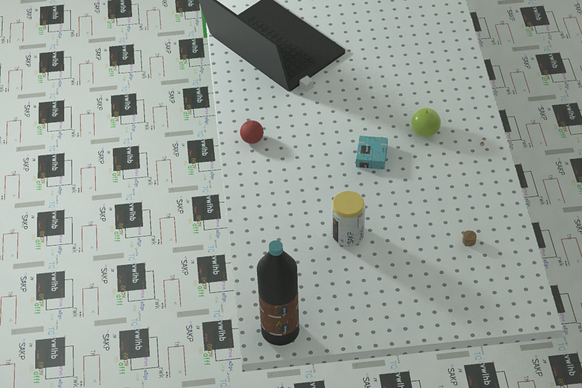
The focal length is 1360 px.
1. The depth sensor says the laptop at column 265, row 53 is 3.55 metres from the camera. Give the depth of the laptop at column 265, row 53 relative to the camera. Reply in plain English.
It's 3.55 metres away.
